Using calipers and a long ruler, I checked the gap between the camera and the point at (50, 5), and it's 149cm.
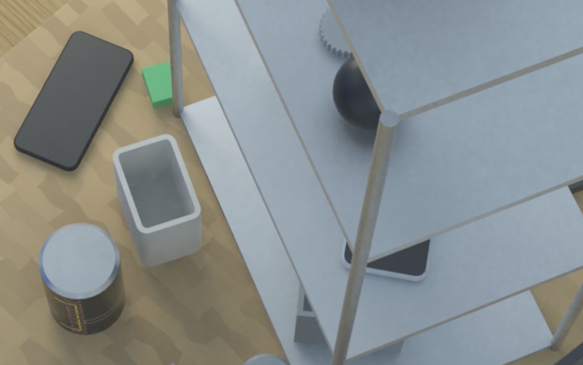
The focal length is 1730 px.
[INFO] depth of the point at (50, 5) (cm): 149
